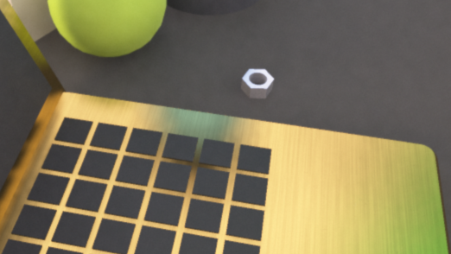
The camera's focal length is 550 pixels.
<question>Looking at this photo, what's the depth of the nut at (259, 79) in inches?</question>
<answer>12.9 inches.</answer>
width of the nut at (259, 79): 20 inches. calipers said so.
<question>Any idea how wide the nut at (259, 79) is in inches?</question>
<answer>Roughly 0.7 inches. The 20 inches figure must have the wrong number or unit.</answer>
